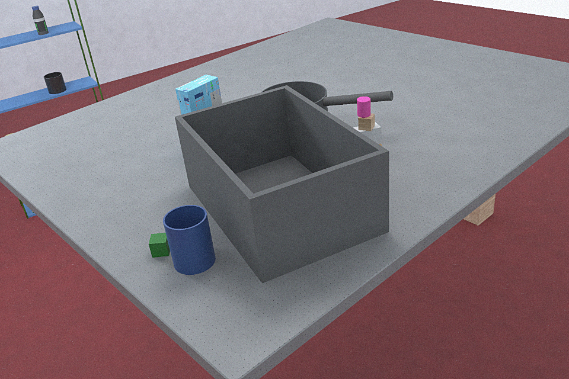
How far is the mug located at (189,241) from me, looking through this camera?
98cm
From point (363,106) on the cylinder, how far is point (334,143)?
17.1cm
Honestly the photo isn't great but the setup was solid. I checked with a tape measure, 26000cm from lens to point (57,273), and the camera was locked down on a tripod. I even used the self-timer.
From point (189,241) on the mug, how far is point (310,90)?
65.5cm
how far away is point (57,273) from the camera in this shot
About 257.6cm, going by the photo. Is 26000cm a typo?
